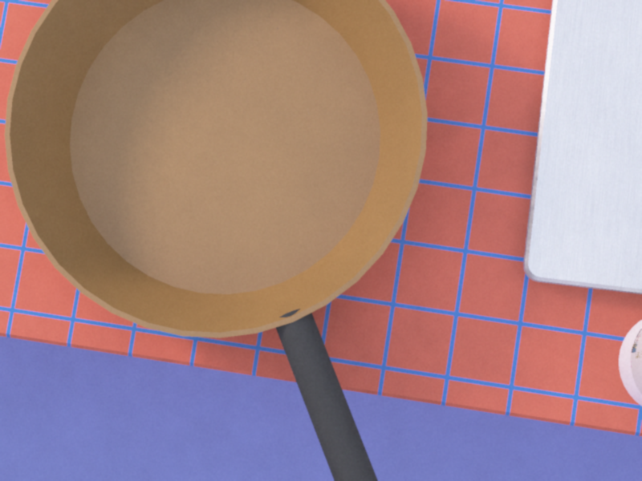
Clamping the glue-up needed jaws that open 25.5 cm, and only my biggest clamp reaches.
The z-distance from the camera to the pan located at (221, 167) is 77.2 cm.
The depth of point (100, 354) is 138.9 cm.
